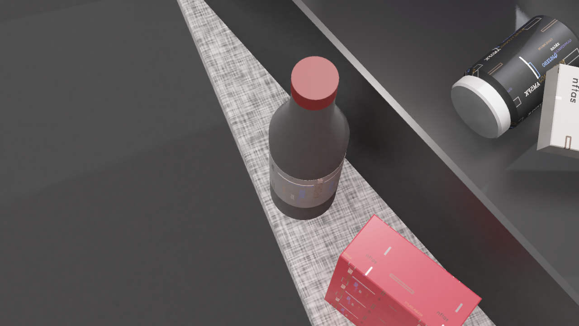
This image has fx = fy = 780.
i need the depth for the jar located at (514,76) 67.1cm
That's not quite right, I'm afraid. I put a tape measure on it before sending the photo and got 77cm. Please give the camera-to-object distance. 77cm
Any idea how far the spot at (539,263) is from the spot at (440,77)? 31.2cm
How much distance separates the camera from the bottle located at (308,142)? 62.3cm
